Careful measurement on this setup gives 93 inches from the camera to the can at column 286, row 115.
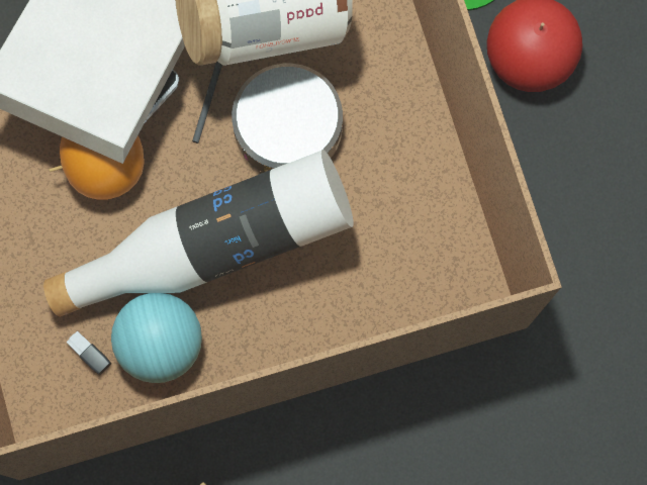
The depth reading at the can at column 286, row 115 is 93 inches.
